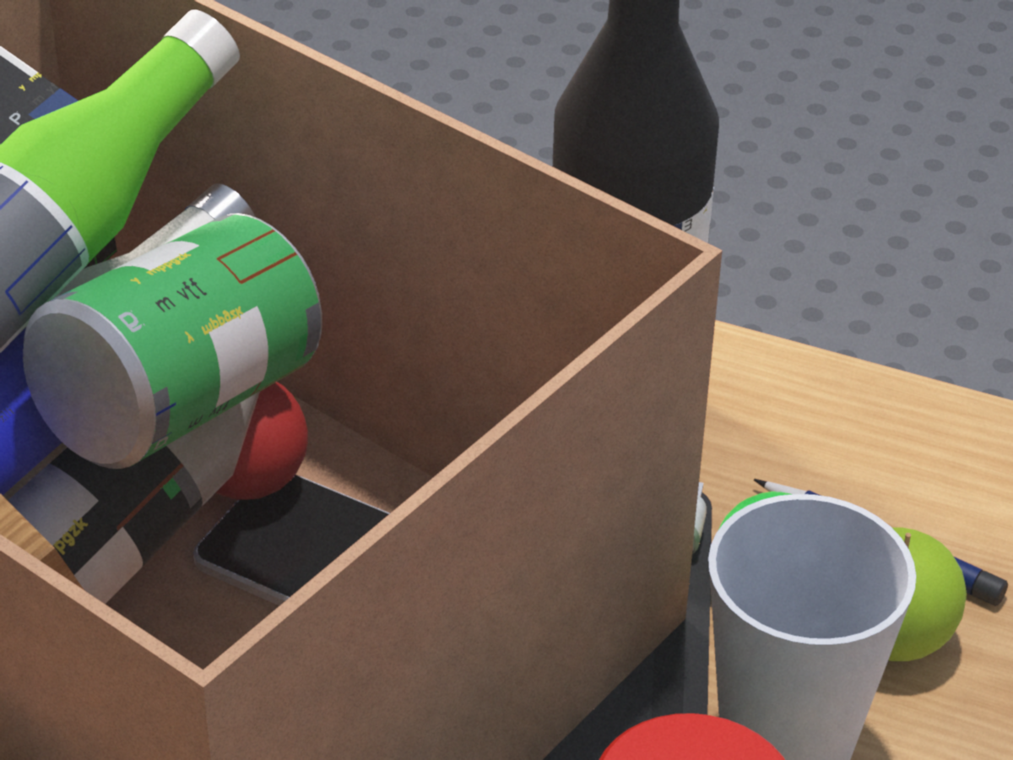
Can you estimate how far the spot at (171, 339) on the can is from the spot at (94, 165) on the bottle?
0.086m
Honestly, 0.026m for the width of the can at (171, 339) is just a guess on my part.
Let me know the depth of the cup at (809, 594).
1.049m
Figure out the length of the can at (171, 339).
0.126m
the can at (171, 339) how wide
0.072m
